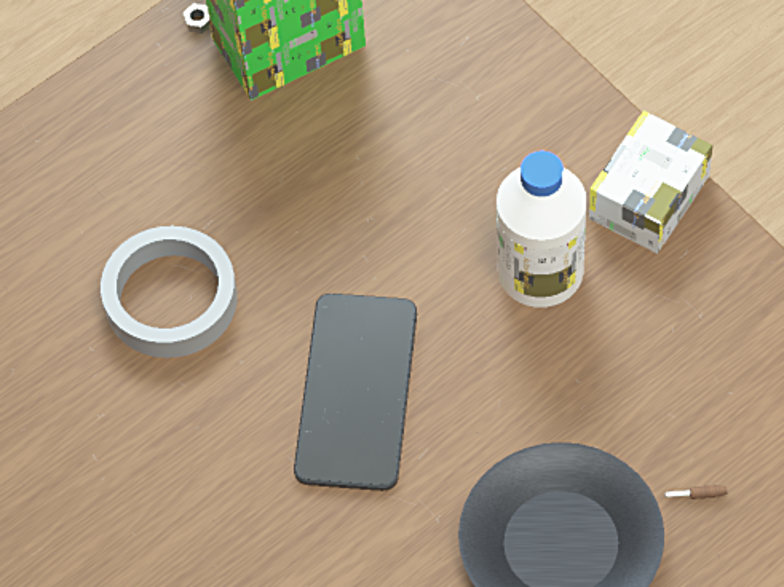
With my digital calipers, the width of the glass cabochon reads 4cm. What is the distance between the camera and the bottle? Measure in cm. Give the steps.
Real span ≈ 6.3 cm
Opposite edges: (497, 229), (585, 229)
Apparent span = 585 − 497 = 88 px
Focal length ≈ 2720 px
Depth = focal length × real span / apparent span = 2720 × 6.3 / 88 = 194.7 cm
